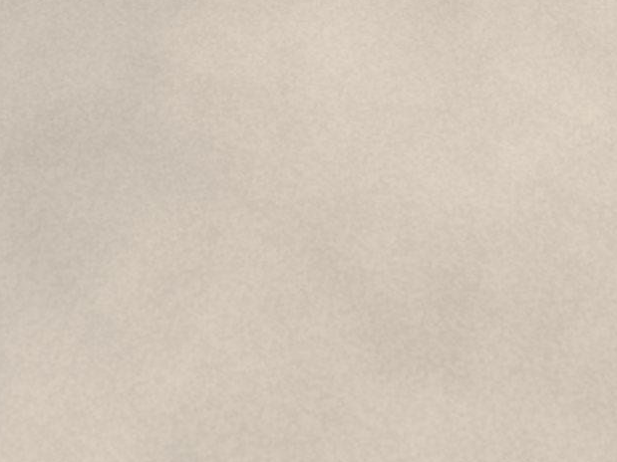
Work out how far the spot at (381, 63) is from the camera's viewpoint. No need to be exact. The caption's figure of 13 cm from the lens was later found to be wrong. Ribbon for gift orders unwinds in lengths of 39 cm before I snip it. 20 cm
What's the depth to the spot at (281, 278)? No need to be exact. 18 cm
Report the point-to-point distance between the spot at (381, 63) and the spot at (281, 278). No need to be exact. 4 cm
